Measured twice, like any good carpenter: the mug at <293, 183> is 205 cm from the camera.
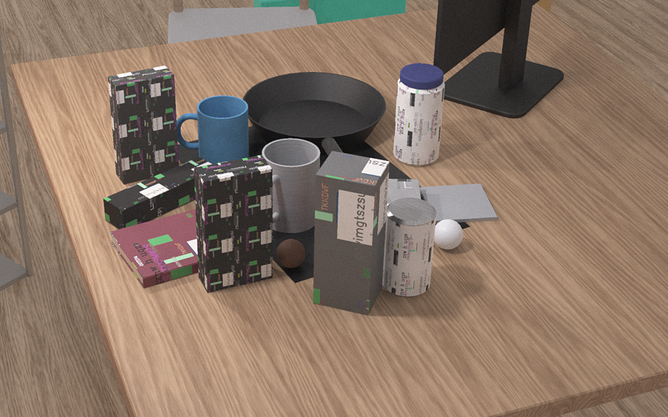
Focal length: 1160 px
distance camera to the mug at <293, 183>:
205 cm
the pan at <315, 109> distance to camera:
251 cm
